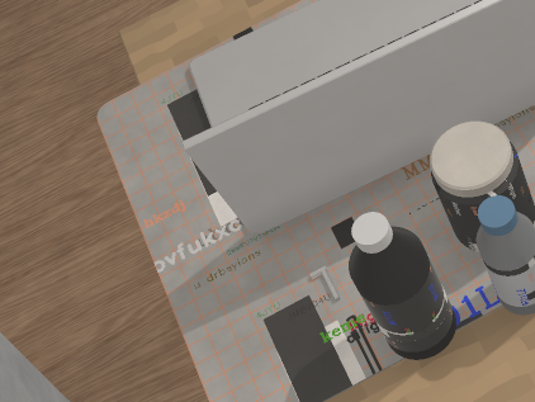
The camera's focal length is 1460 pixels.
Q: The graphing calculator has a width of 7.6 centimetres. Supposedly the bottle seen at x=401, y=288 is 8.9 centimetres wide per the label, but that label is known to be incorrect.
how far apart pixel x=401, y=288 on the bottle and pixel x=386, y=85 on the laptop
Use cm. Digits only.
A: 17.3
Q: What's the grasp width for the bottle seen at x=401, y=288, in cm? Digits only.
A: 6
